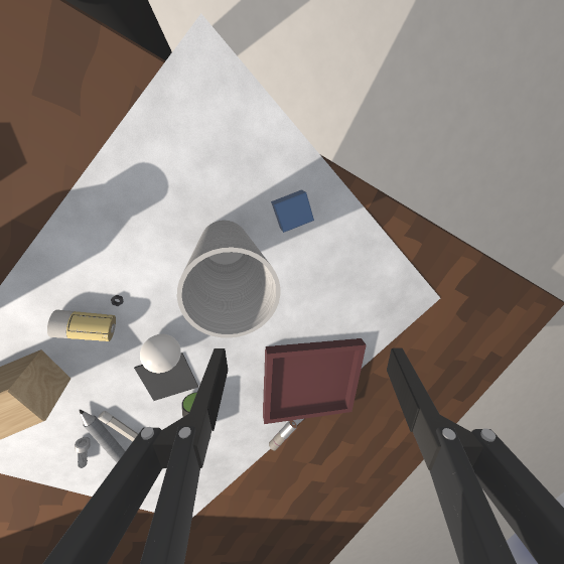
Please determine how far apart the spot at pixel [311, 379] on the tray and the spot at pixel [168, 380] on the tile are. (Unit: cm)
18.1
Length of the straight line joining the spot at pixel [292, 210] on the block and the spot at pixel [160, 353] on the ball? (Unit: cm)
19
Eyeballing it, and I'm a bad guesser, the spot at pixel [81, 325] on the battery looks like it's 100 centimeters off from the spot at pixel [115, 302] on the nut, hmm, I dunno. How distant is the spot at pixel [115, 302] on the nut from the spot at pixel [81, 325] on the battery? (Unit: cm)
3.5
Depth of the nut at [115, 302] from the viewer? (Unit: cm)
29.3
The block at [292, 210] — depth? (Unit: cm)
27.4
